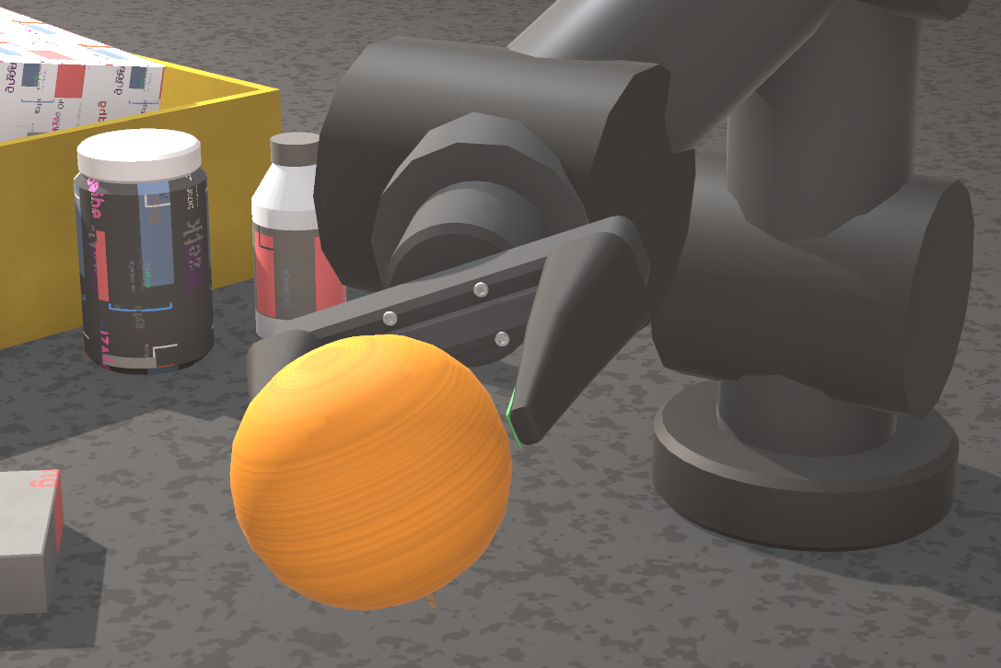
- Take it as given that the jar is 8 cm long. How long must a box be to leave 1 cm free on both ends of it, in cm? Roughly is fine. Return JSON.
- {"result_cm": 10}
